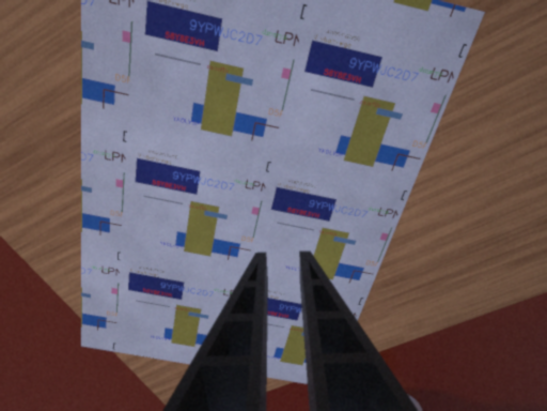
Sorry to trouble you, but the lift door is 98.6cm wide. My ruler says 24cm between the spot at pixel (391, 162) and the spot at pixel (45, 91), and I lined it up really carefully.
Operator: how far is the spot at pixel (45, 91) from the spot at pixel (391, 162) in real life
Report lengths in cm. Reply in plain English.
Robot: It comes to 24cm.
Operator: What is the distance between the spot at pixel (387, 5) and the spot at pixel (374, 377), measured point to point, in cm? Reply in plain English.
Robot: Straight line: 21.4cm.
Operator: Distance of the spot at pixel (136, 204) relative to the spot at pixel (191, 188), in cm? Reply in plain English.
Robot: It comes to 4.6cm.
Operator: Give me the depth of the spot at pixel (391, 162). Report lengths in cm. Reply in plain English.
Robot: The camera is 28.4cm from the spot at pixel (391, 162).
